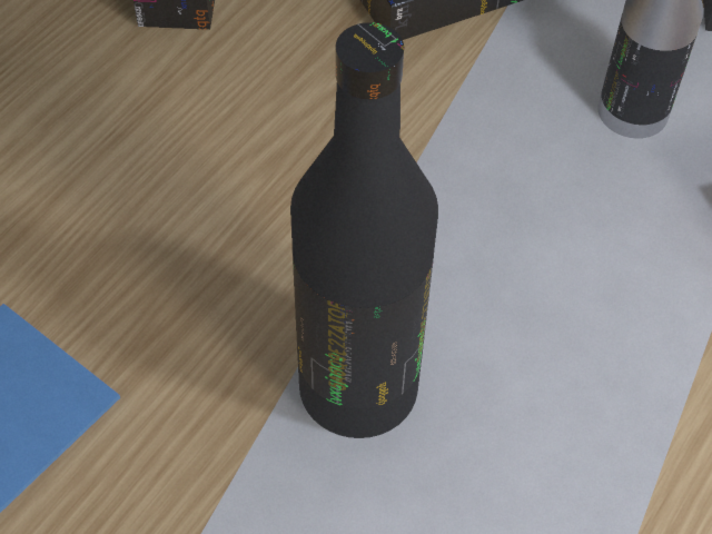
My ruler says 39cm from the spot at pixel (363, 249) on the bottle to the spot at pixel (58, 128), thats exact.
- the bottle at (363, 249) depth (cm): 60.7
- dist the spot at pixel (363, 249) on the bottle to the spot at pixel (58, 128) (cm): 39
